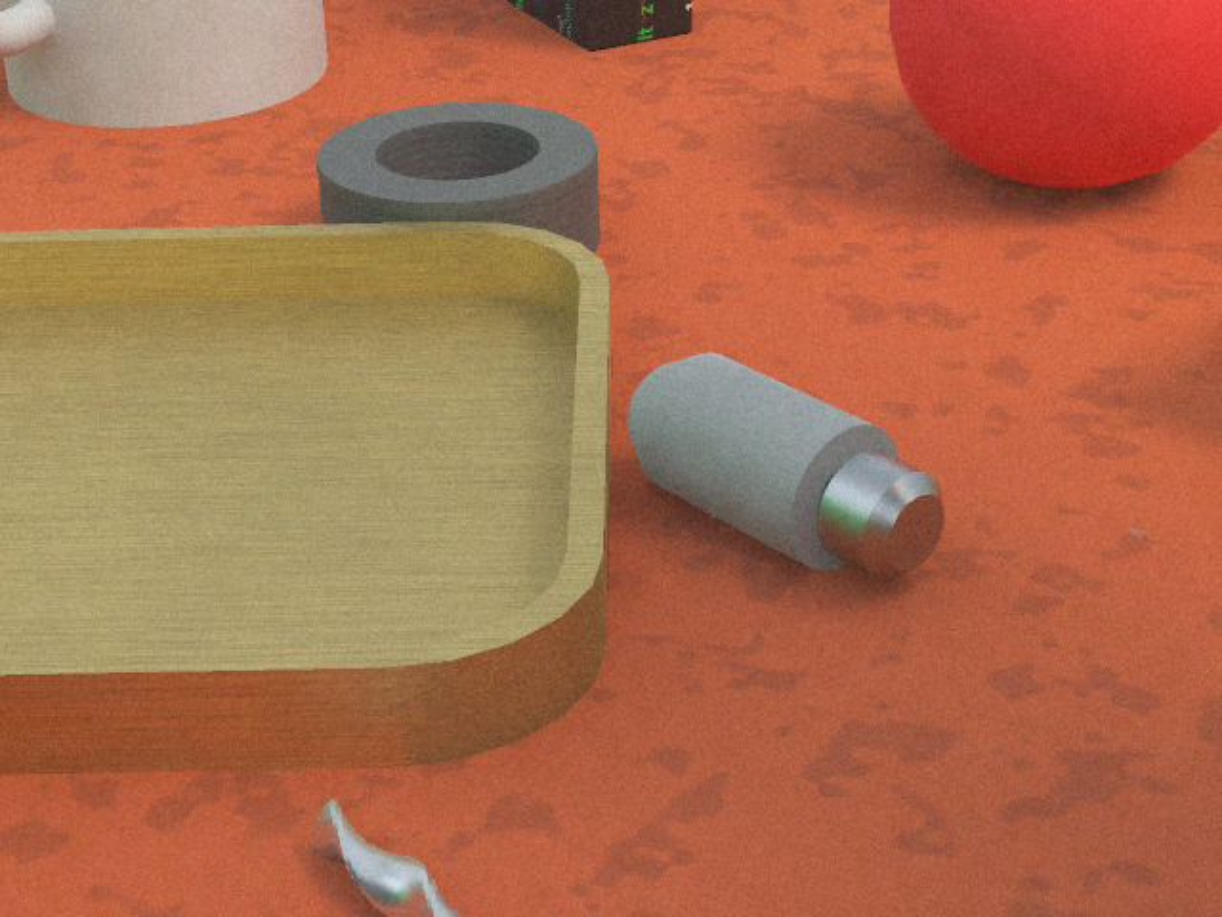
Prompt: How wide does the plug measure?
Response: 2.2 cm

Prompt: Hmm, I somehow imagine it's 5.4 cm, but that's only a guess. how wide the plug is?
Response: 2.2 cm

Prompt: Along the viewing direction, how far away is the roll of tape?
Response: 47.1 cm

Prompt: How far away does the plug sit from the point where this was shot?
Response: 33.8 cm

